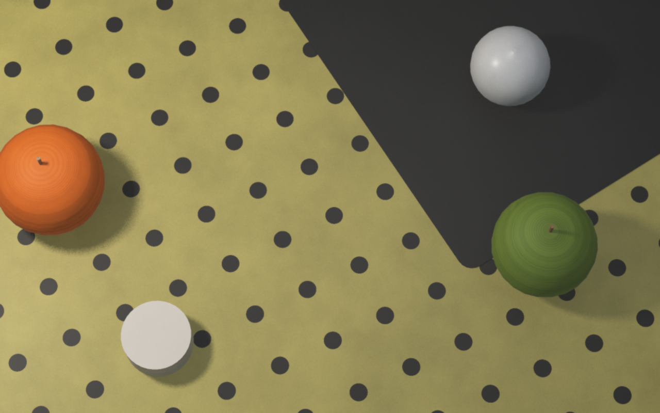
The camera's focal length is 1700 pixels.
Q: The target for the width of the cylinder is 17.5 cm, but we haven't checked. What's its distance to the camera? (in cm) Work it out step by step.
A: Actual span ≈ 4.7 cm
Opposite edges: (125, 351), (189, 325)
Span in the image = √((189 - 125)² + (351 - 325)²) = 69 px
Depth = focal length × actual span / span in the image = 1700 × 4.7 / 69 = 115.8 cm
